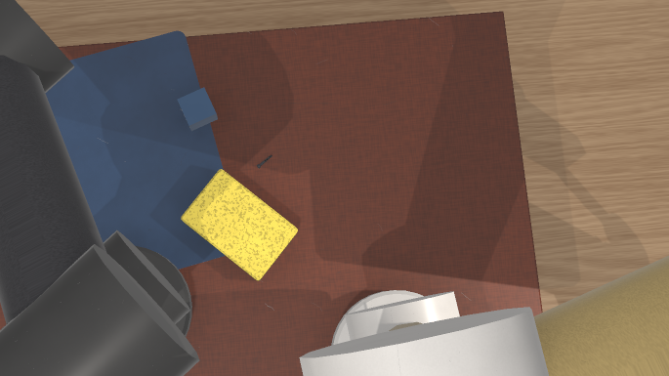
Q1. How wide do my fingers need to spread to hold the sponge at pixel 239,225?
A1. 0.072 metres

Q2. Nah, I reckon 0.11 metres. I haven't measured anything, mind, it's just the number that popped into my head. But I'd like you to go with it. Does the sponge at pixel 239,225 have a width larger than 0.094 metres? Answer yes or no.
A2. No

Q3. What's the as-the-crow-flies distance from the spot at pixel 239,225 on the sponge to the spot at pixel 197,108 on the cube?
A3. 0.138 metres

